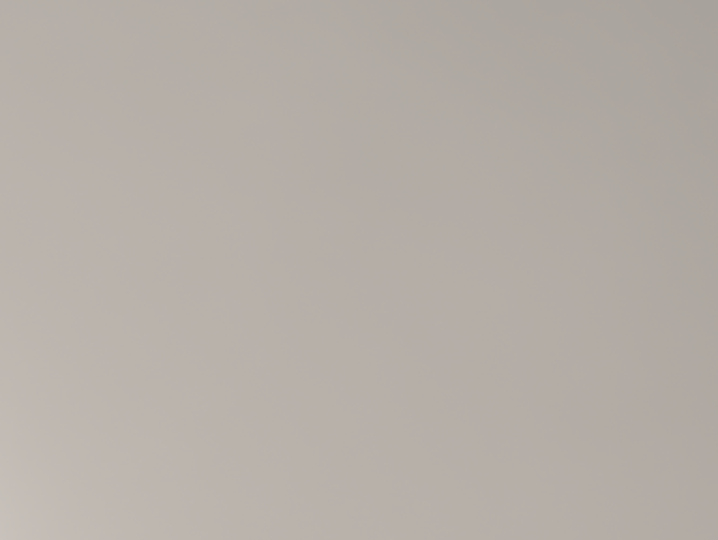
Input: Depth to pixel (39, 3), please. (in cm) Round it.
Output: 28cm.
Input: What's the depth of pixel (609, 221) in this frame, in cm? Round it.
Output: 26cm.
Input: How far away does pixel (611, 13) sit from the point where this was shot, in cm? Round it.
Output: 30cm.
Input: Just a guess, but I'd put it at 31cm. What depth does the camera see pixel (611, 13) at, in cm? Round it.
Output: 30cm.
